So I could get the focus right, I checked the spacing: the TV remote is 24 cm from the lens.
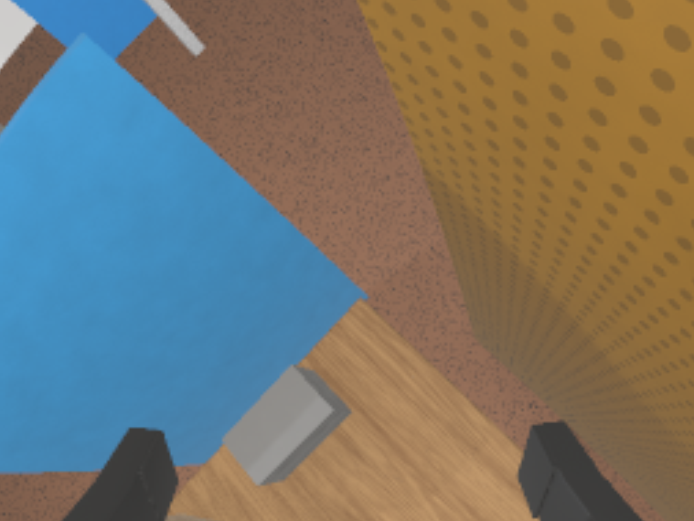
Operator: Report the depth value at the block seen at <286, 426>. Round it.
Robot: About 39 cm.
